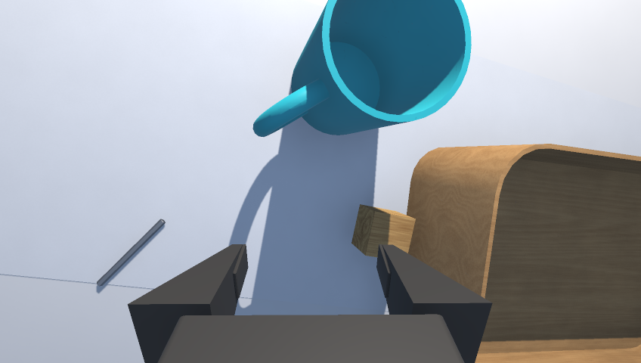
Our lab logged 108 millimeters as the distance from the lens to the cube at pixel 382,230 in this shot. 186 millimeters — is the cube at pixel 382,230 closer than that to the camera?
yes
